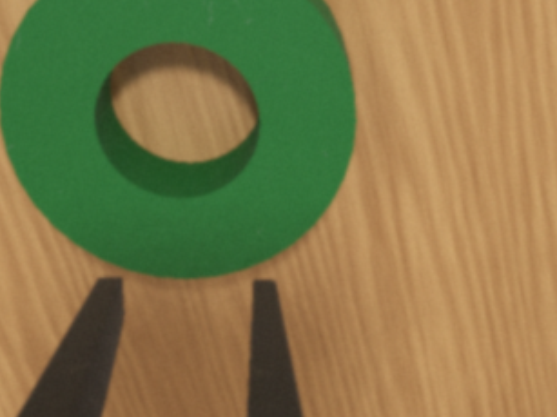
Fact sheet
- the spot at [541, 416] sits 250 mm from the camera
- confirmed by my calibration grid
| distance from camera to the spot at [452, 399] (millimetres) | 248 |
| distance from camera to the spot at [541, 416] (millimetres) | 250 |
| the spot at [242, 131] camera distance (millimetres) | 218 |
